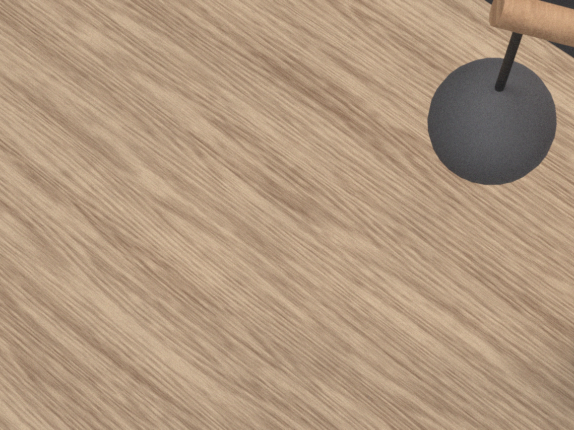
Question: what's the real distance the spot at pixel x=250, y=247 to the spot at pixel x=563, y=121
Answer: Around 20.4 centimetres.

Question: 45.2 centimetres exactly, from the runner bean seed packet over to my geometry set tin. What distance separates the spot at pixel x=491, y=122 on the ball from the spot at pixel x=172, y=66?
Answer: Around 36.2 centimetres.

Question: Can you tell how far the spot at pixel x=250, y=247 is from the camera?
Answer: Around 63.1 centimetres.

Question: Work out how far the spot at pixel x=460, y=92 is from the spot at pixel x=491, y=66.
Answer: Around 1.4 centimetres.

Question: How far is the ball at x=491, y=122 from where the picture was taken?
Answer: Around 35.1 centimetres.

